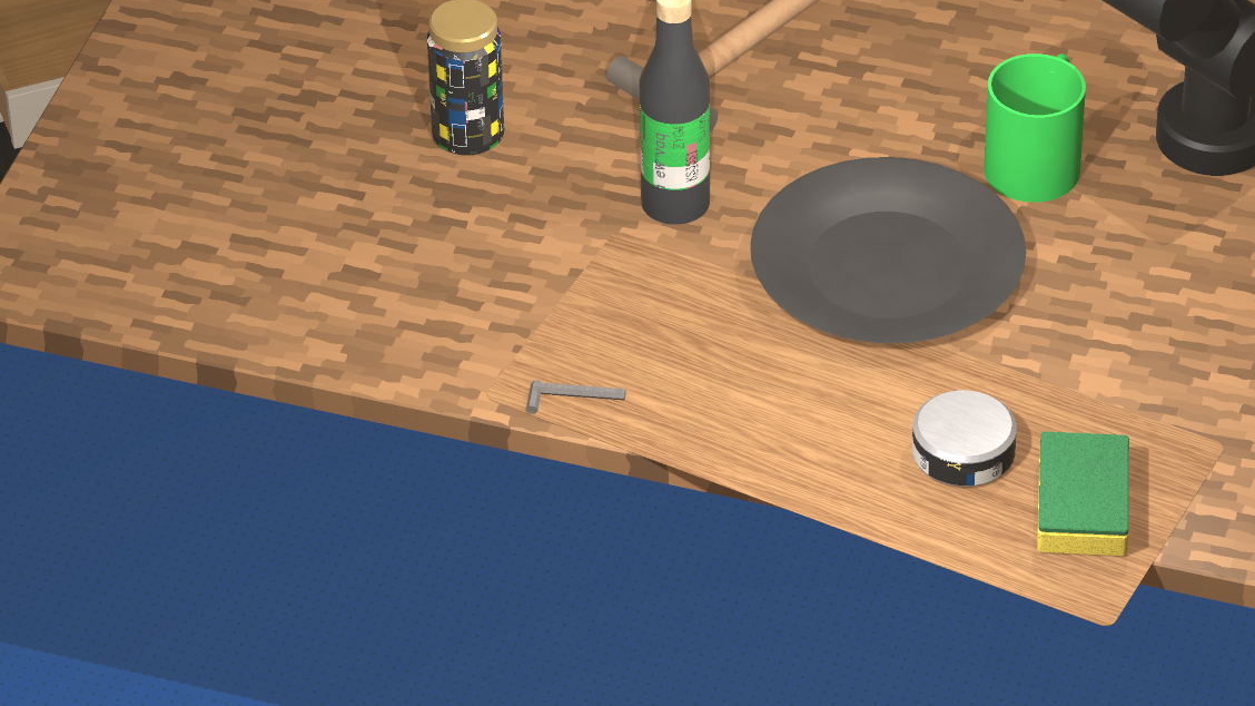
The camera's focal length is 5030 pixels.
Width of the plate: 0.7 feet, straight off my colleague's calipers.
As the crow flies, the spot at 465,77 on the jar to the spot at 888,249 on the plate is 1.2 feet.
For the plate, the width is 0.7 feet.
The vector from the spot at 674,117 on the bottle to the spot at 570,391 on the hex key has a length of 0.8 feet.
